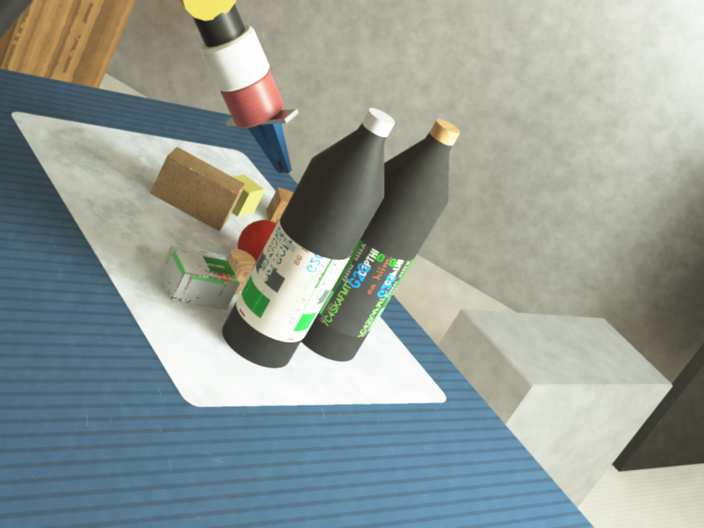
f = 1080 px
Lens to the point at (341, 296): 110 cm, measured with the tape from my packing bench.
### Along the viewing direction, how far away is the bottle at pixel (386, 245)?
107.1 cm.

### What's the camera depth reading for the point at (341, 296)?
110 cm.

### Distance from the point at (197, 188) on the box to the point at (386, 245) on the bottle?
27.7 cm.

